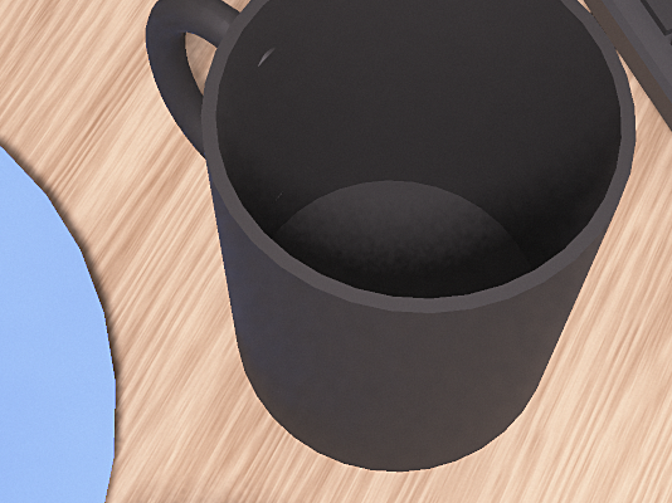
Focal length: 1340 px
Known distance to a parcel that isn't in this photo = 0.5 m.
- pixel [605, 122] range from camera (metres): 0.29
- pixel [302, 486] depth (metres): 0.36
